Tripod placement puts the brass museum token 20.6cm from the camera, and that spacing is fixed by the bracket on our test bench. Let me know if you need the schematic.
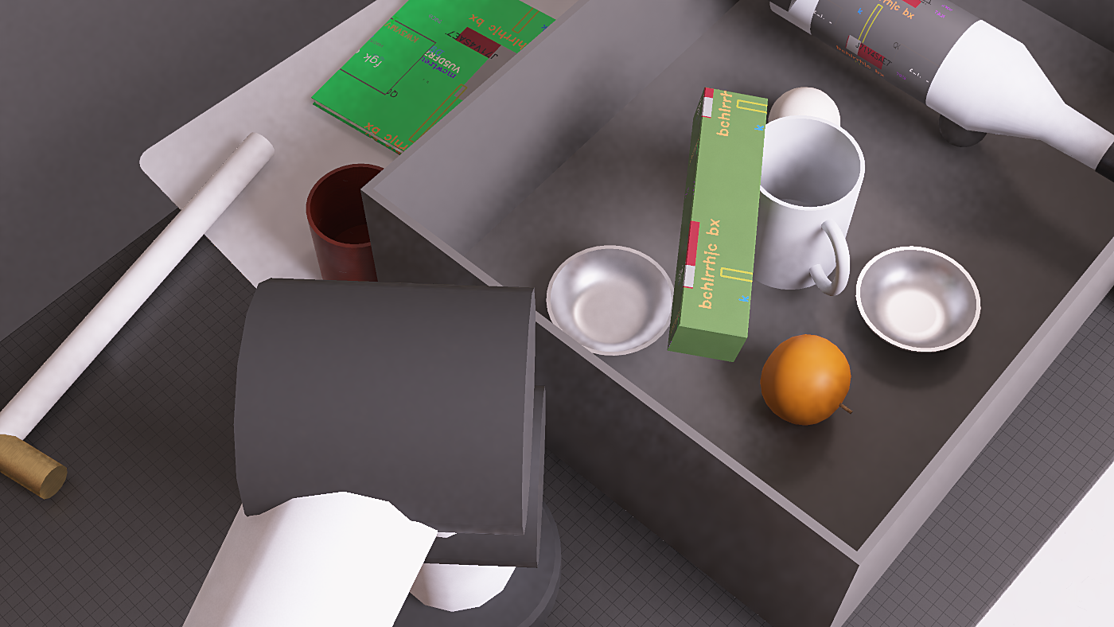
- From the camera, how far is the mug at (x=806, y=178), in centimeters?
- 114.8cm.
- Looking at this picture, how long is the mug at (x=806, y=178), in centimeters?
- 13cm.
